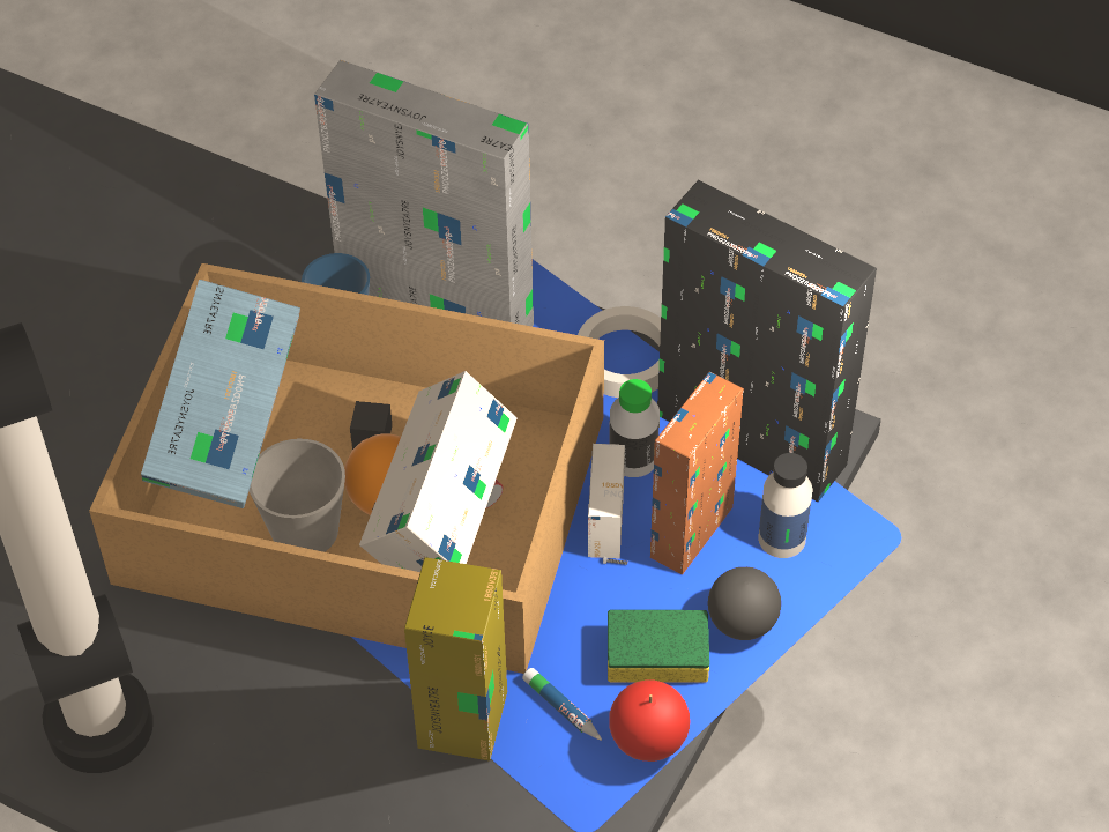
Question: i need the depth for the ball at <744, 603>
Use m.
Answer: The ball at <744, 603> has a depth from the camera of 2.1 meters.

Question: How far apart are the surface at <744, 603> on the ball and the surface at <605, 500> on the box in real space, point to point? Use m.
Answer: From the surface at <744, 603> on the ball to the surface at <605, 500> on the box it is 0.16 meters.

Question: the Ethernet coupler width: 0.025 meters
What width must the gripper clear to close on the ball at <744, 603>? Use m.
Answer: The width of the ball at <744, 603> is 0.07 meters.

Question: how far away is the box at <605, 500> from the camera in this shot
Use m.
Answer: The distance from the camera to the box at <605, 500> is 2.16 meters.

